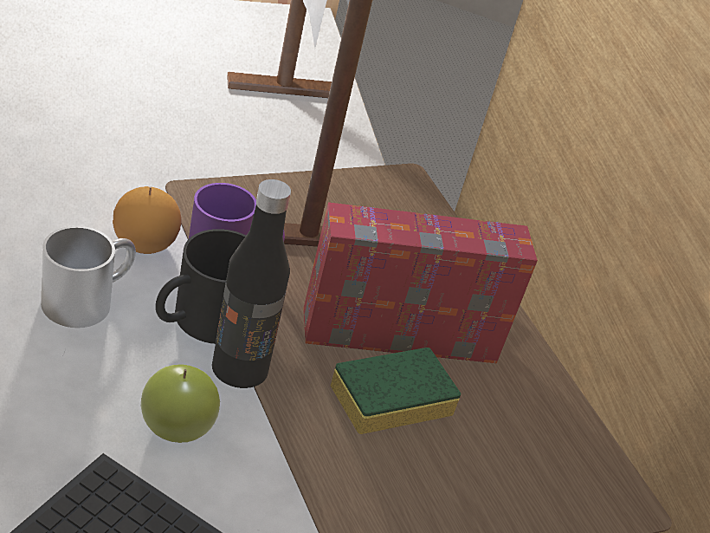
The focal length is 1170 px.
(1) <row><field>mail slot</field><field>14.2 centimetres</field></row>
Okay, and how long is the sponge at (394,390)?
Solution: 11.9 centimetres
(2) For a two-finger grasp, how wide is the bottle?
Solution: 5.8 centimetres
